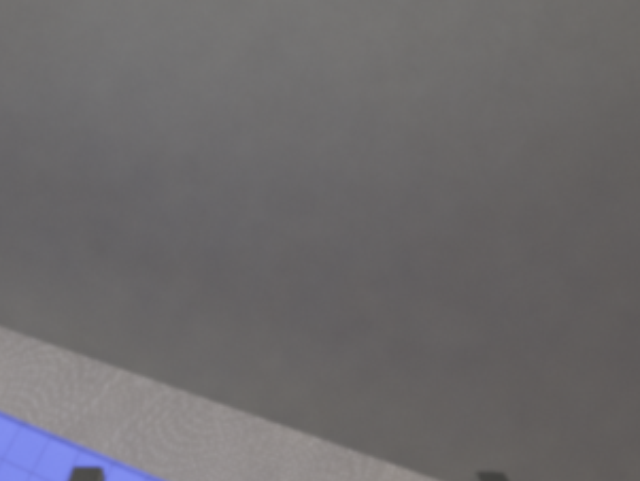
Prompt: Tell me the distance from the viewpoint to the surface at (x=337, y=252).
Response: 23.4 in

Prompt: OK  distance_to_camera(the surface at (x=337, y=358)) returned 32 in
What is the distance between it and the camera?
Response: 32 in

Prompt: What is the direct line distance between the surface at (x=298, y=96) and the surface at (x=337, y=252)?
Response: 7.3 in

